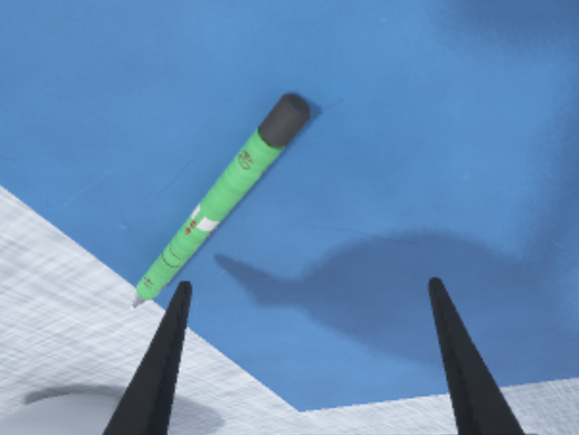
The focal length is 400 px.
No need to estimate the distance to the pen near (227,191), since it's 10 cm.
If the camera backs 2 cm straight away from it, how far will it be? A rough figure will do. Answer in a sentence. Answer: That comes to 12 cm.
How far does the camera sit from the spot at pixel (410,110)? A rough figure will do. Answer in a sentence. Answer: The camera sees the spot at pixel (410,110) at a depth of 9 cm.
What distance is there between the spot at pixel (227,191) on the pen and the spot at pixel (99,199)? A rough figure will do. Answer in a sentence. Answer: Measured in 3D, the distance from the spot at pixel (227,191) on the pen to the spot at pixel (99,199) is 4 cm.
